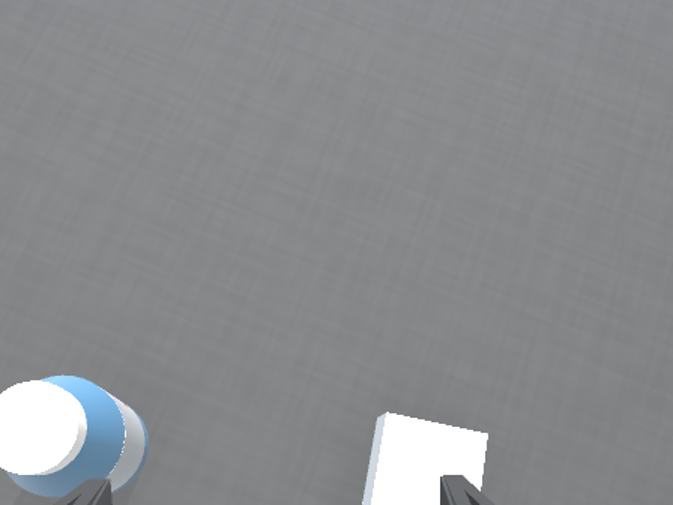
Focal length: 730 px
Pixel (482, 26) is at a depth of 444 millimeters.
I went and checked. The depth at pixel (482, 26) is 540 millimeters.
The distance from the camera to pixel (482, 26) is 540 millimeters.
